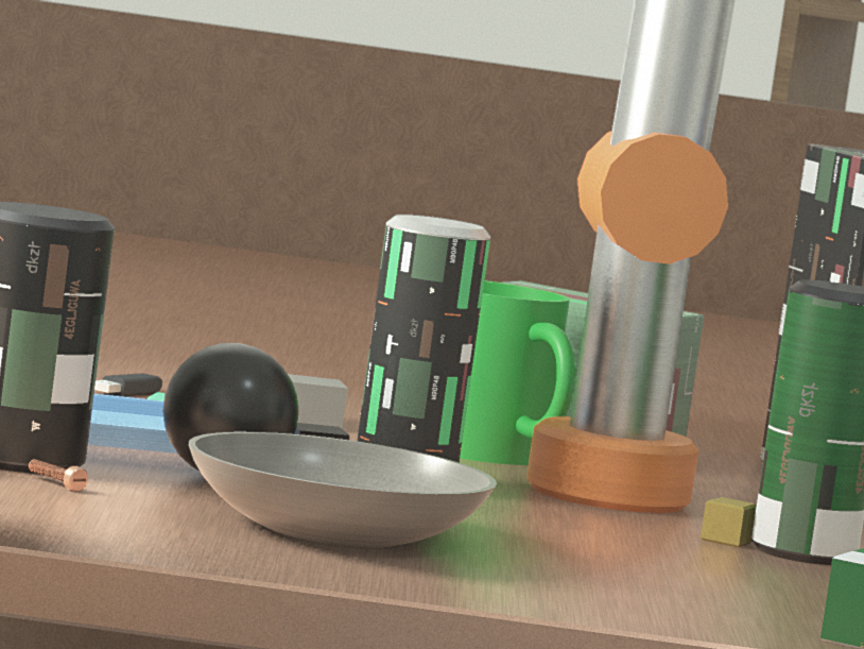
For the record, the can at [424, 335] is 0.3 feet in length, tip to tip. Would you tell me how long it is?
0.3 feet

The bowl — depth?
4.2 feet

